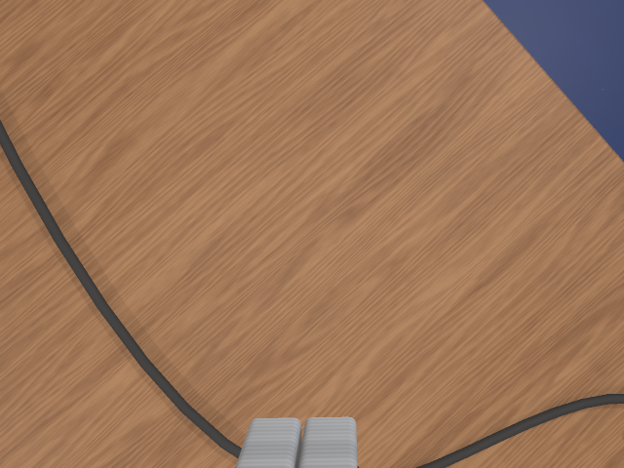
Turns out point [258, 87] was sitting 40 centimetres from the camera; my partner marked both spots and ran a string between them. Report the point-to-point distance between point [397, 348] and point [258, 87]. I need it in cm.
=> Straight line: 22.9 centimetres.
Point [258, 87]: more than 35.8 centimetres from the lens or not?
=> yes
